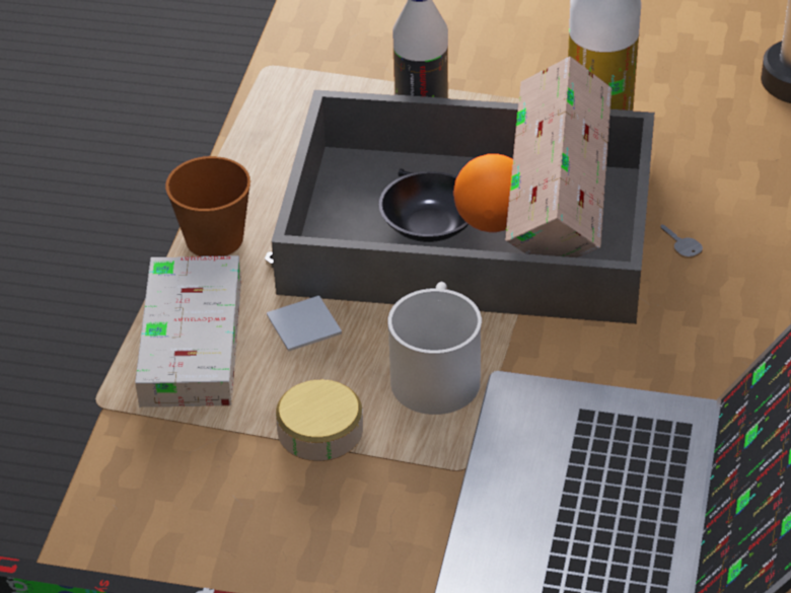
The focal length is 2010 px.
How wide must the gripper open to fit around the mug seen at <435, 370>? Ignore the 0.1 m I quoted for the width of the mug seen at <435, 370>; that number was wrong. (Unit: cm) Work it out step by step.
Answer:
Depth ≈ 196.4 cm
Edge pixels: (389, 348), (480, 348)
Size in pixels = 480 - 389 = 91 px
Actual size = depth × size in pixels / focal length = 196.4 × 91 / 2010 = 8.9 cm
